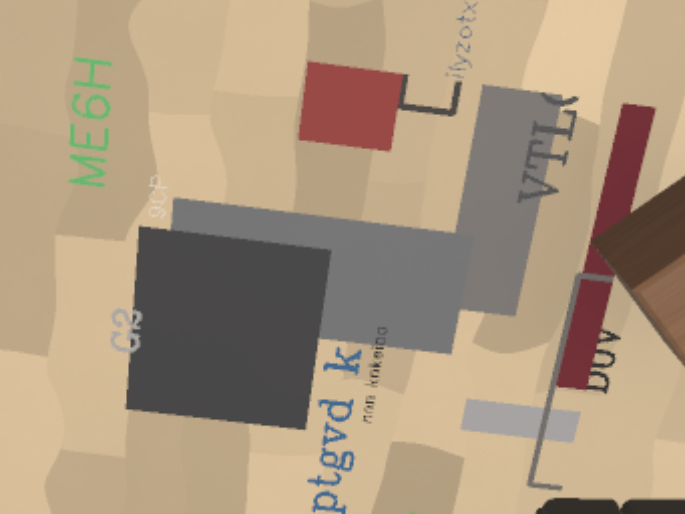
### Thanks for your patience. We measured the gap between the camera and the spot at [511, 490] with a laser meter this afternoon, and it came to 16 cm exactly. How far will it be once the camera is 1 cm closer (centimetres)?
15 cm

